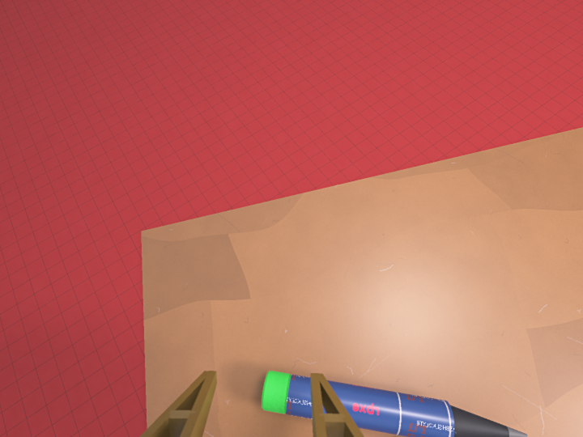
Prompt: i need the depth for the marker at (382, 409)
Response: About 150mm.

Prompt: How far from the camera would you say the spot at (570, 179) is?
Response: It's roughly 214mm from the lens.

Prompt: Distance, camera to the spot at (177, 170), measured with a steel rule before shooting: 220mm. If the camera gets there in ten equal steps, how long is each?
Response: Going by the figure you gave, it's 22mm.

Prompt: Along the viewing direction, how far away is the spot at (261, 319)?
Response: Depth: 174mm.

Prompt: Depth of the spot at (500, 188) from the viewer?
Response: That's 198mm.

